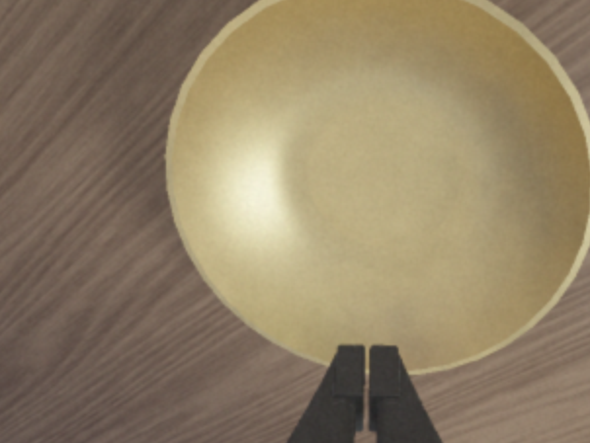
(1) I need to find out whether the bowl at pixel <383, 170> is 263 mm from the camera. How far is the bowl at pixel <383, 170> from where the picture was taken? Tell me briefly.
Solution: The depth of the bowl at pixel <383, 170> is 228 mm.
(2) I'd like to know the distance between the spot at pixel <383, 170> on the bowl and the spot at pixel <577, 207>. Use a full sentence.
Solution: The Euclidean distance from the spot at pixel <383, 170> on the bowl to the spot at pixel <577, 207> measures 92 mm.
